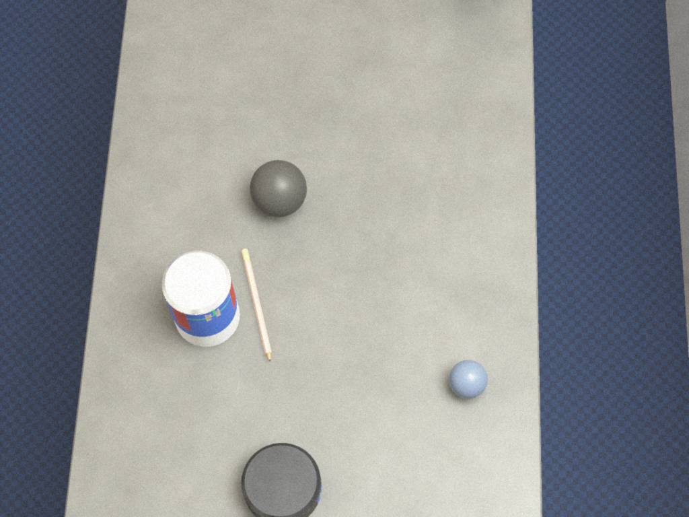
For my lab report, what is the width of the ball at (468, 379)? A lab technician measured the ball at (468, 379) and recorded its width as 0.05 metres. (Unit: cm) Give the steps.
Physical size ≈ 5.0 cm (your figure)
So the width is 5.0 cm.
